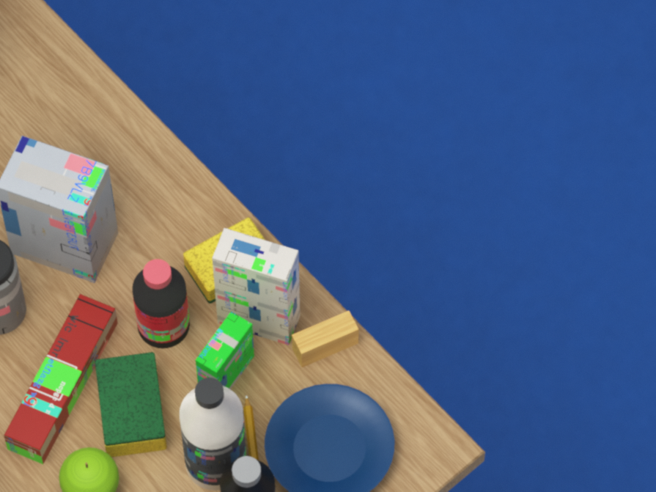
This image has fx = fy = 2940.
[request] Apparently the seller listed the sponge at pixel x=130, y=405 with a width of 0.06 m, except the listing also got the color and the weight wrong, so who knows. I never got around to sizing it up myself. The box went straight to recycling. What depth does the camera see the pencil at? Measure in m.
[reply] 3.22 m
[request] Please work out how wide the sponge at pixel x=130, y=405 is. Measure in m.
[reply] 0.07 m
